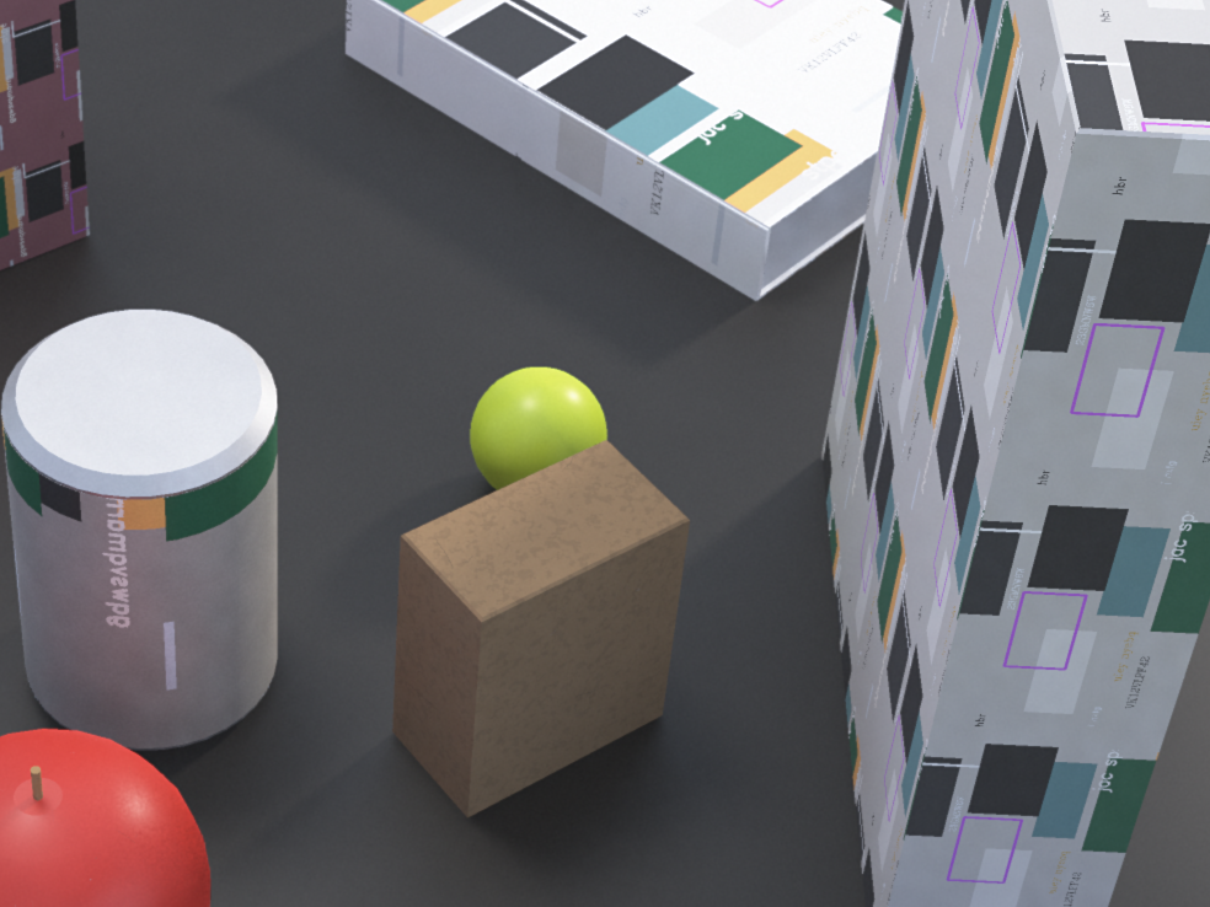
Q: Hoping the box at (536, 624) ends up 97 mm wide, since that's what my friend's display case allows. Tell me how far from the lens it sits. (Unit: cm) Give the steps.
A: Real size ≈ 9.6 cm
Opposite edges: (394, 697), (687, 543)
Apparent size = sqrt((687 - 394)^2 + (697 - 543)^2) = 331 px
Focal length ≈ 2790 px
Depth = focal length * real size / apparent size = 2790 * 9.6 / 331 = 80.9 cm
